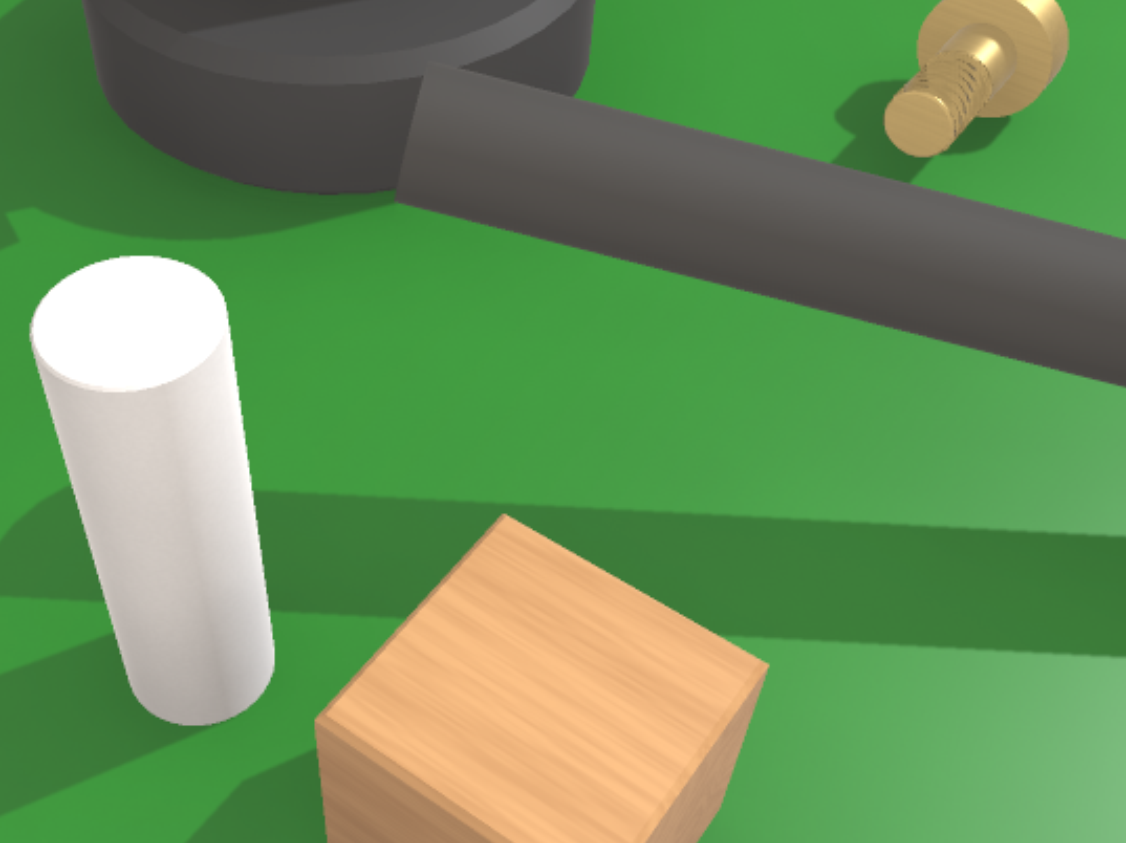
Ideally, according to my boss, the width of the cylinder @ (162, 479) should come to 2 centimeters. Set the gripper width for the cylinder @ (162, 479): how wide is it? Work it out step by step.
Distance from the camera ≈ 19.0 cm
Endpoints: (80, 514), (247, 466)
Size in pixels = √((247 − 80)² + (514 − 466)²) = 174 px
Focal length ≈ 1420 px
Physical size = distance from the camera × size in pixels ÷ focal length = 19.0 × 174 ÷ 1420 = 2.3 cm
